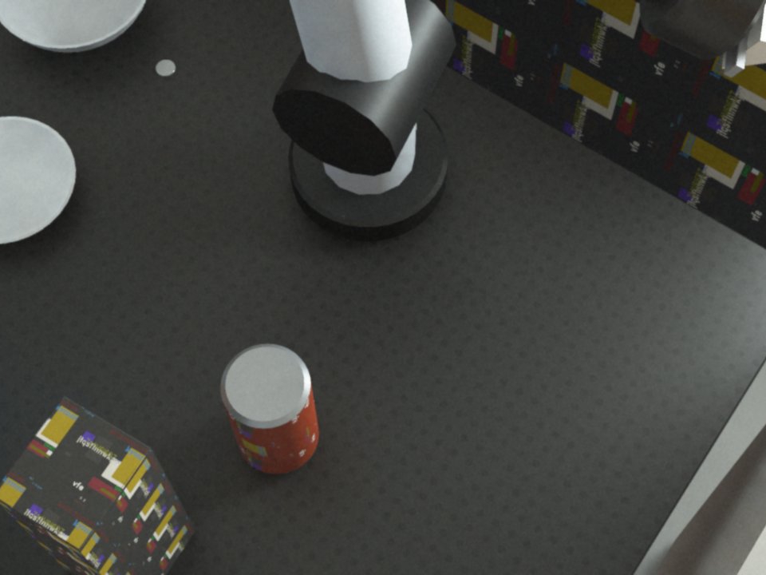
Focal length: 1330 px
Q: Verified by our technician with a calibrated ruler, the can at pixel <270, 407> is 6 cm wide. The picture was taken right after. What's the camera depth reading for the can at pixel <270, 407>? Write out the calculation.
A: True size = 6.0 cm (your figure)
Edge pixels: (229, 419), (313, 398)
Size in the image = √((313 − 229)² + (419 − 398)²) = 87 px
Depth = focal length × true size / size in the image = 1330 × 6.0 / 87 = 91.7 cm
